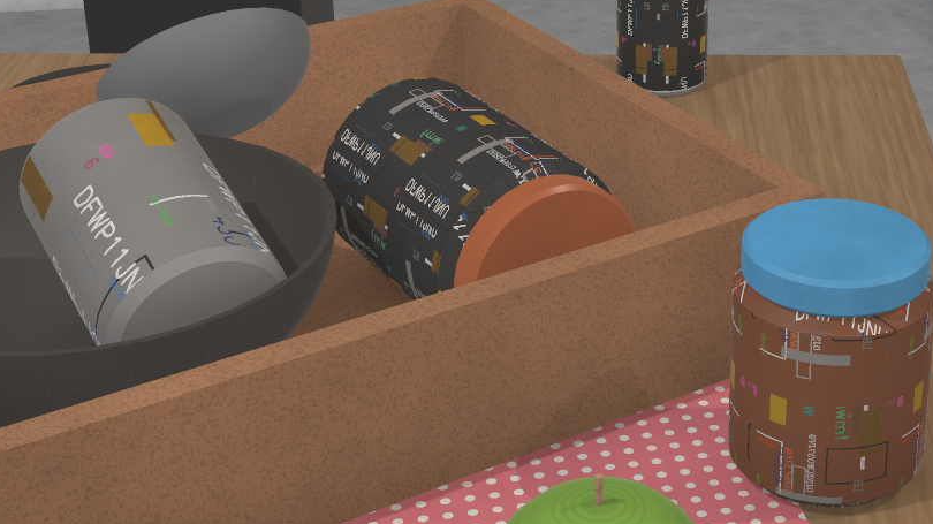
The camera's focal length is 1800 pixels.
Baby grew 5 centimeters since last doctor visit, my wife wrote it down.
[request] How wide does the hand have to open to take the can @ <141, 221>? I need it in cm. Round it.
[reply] 7 centimeters
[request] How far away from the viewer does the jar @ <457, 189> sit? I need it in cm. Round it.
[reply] 73 centimeters
